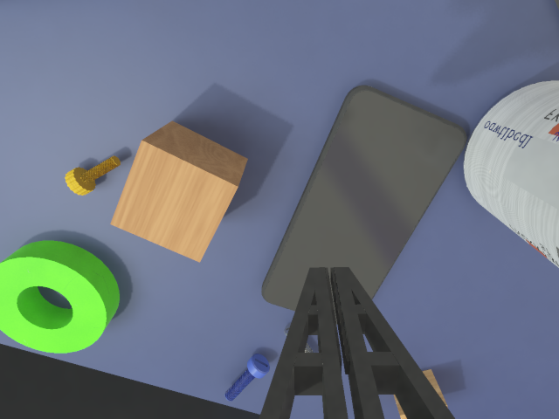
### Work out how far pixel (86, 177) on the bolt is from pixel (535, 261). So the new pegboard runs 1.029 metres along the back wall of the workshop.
Around 0.268 metres, point to point.

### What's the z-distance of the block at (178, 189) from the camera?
Roughly 0.159 metres from the viewpoint.

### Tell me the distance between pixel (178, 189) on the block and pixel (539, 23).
Around 0.186 metres, point to point.

